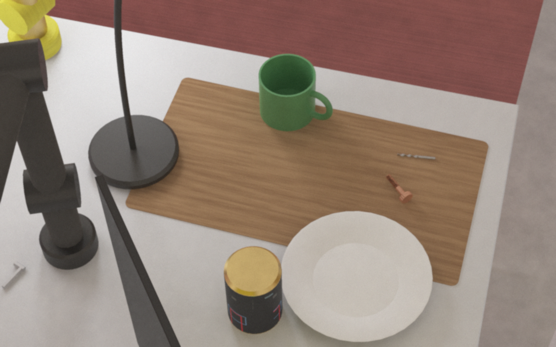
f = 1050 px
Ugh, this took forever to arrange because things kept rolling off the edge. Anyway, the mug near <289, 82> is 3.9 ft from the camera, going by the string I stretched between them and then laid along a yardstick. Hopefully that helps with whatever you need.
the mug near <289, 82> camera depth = 3.9 ft
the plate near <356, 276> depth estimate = 3.4 ft
